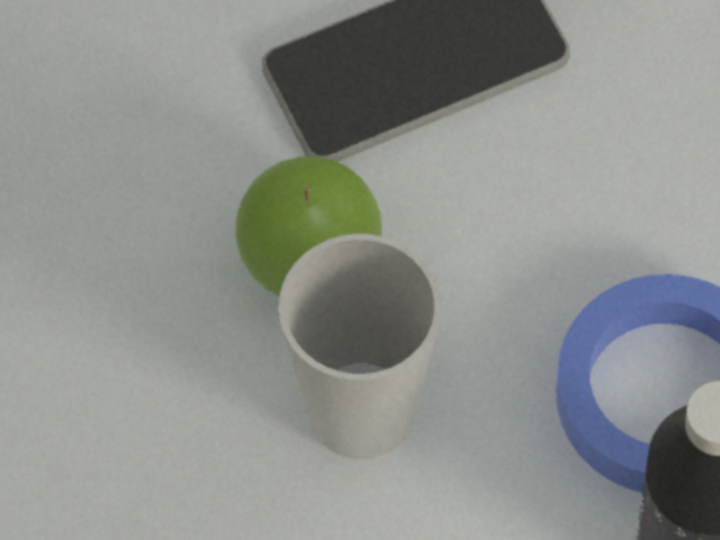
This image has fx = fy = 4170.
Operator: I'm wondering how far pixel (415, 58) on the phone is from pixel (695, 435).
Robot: The vector from pixel (415, 58) on the phone to pixel (695, 435) has a length of 0.34 m.
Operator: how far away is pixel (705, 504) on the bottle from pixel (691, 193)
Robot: Pixel (705, 504) on the bottle and pixel (691, 193) are 0.26 m apart.
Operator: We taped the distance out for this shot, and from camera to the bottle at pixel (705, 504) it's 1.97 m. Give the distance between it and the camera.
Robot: Measured from the camera, the bottle at pixel (705, 504) is 1.97 m away.
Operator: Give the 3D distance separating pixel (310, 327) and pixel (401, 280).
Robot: Straight-line distance, pixel (310, 327) to pixel (401, 280): 0.06 m.
